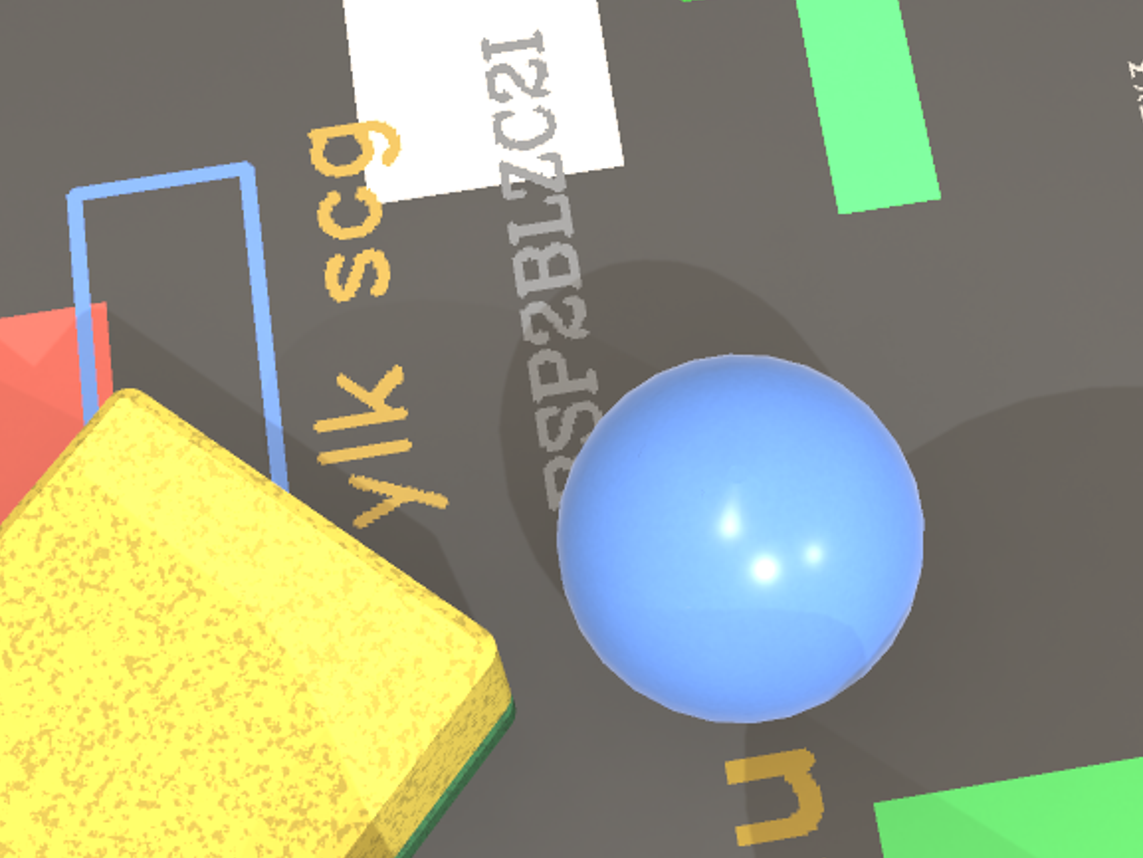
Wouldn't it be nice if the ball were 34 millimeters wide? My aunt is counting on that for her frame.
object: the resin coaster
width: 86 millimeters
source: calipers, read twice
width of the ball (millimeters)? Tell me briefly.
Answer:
roughly 41 millimeters
